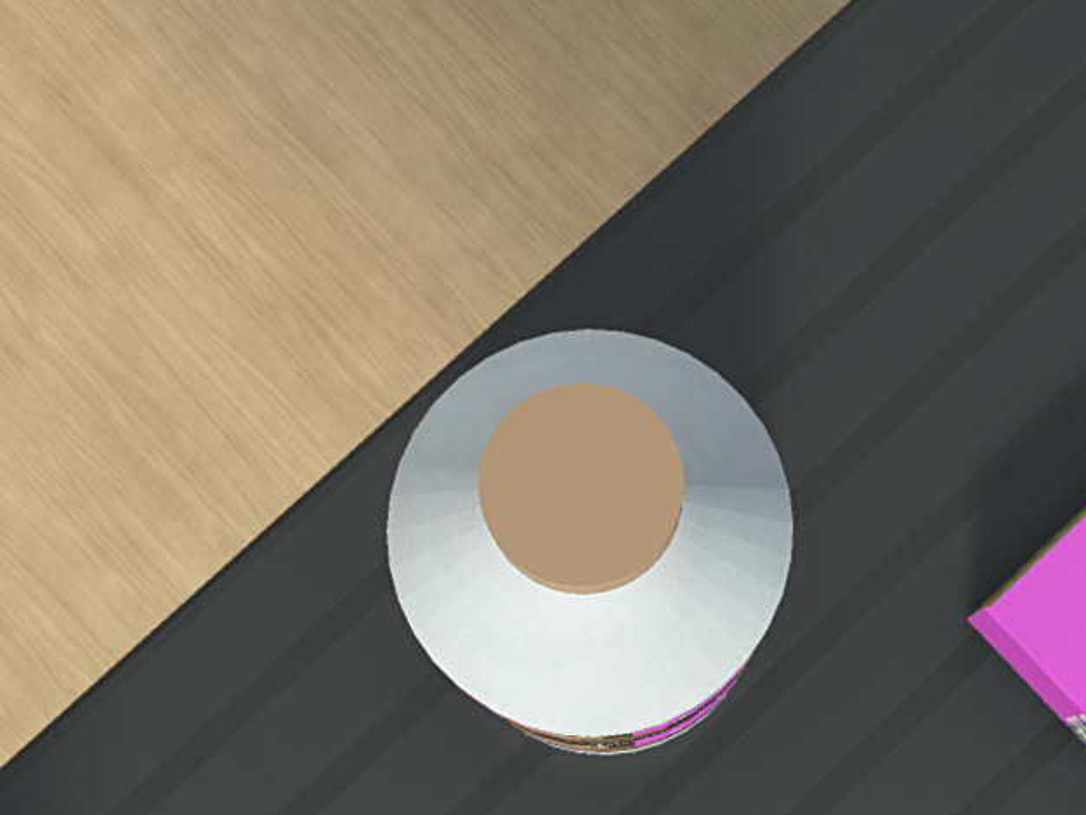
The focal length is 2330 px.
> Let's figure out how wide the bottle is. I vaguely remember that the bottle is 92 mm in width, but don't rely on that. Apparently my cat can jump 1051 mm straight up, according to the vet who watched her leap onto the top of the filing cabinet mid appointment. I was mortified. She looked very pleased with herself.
approximately 67 mm
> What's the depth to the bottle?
approximately 338 mm
